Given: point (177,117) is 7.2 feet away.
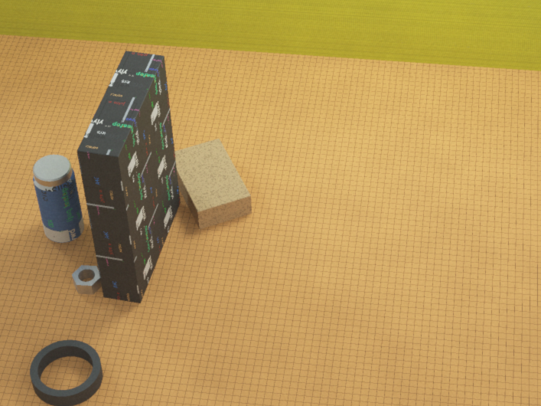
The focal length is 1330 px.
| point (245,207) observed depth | 6.6 feet. |
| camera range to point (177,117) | 7.2 feet. |
